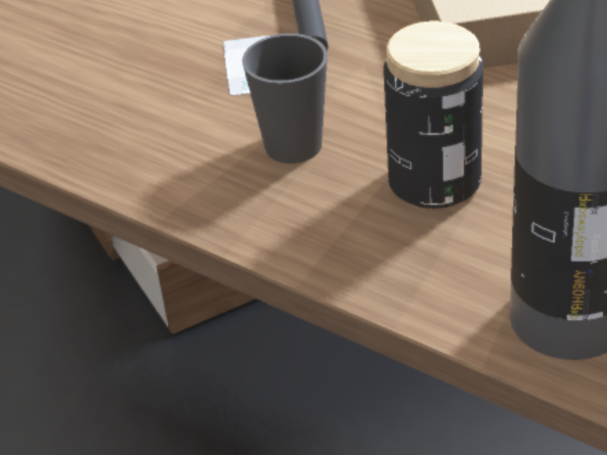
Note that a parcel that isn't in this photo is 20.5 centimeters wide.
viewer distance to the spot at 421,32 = 107.9 centimeters
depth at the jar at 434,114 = 106.1 centimeters
